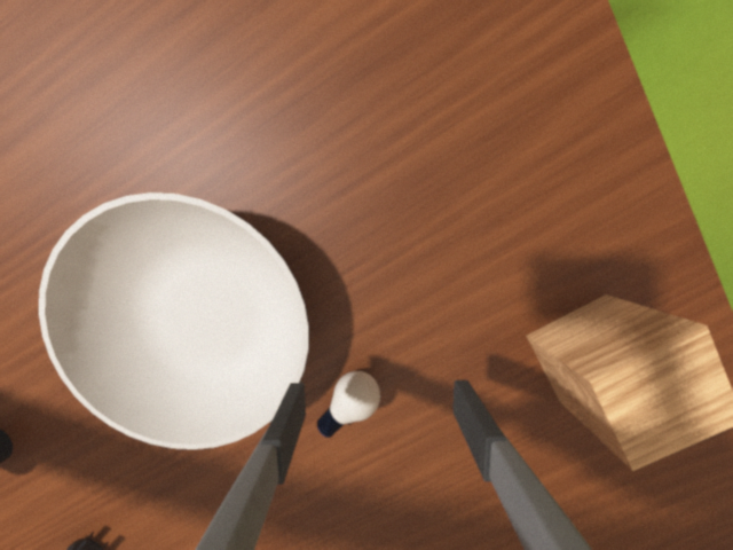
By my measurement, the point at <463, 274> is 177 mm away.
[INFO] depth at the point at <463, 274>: 177 mm
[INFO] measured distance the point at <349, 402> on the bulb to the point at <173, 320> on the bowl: 121 mm
